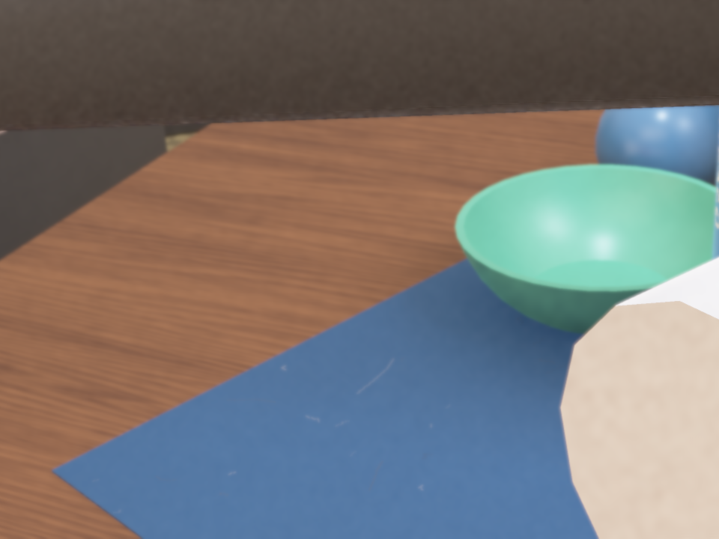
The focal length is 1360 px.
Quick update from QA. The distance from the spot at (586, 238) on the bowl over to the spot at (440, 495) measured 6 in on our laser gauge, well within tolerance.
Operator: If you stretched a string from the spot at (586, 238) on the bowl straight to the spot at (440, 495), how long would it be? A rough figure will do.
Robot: 6 in
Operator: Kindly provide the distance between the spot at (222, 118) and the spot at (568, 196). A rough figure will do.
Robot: 12 in
